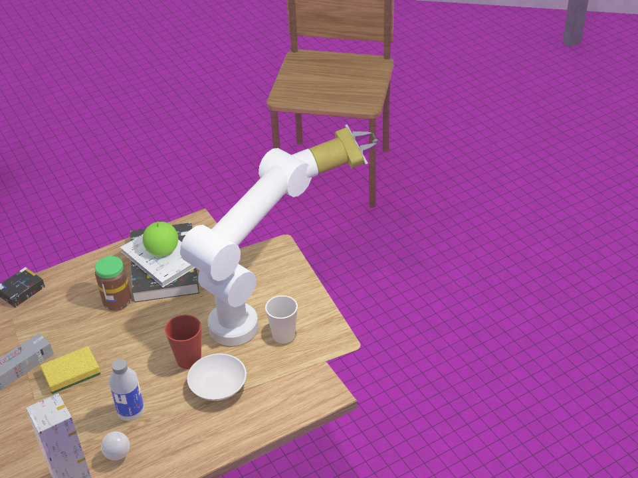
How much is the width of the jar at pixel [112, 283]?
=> Approx. 0.07 metres
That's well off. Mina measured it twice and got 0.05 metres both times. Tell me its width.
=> 0.05 metres
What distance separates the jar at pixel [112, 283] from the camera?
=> Approx. 1.68 metres
